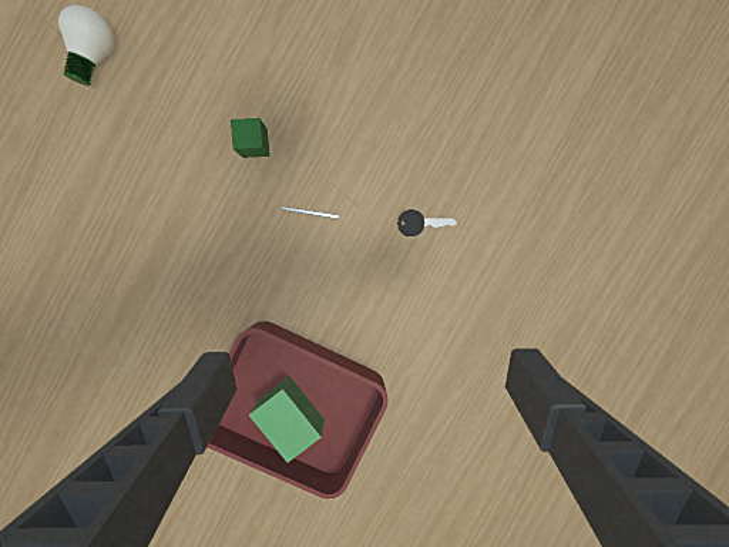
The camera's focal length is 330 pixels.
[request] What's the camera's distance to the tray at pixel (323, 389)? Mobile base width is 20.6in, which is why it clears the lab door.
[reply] ~11.3in.
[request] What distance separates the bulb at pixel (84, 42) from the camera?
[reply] ~9.5in.
